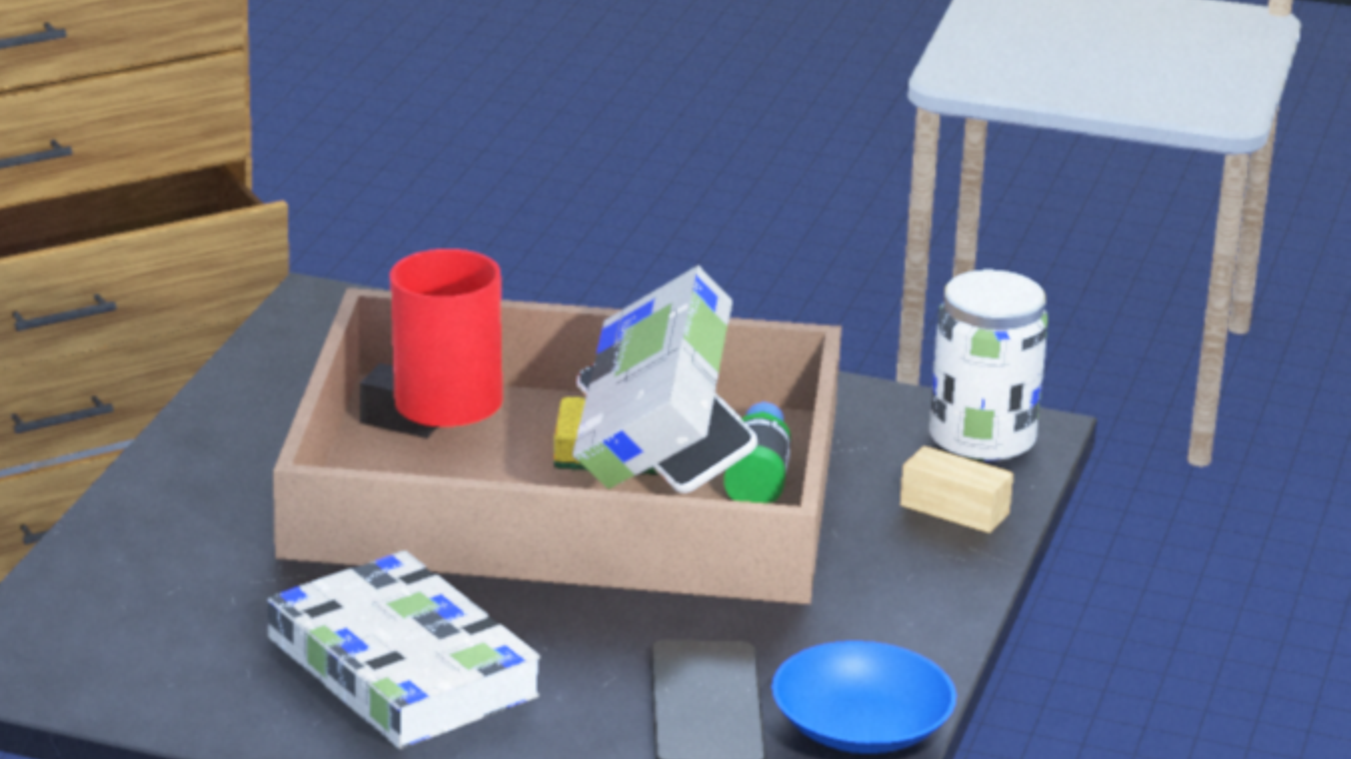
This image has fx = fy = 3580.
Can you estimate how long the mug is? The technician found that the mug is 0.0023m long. I think there's been a mix-up: it looks like 0.14m, not 0.0023m.
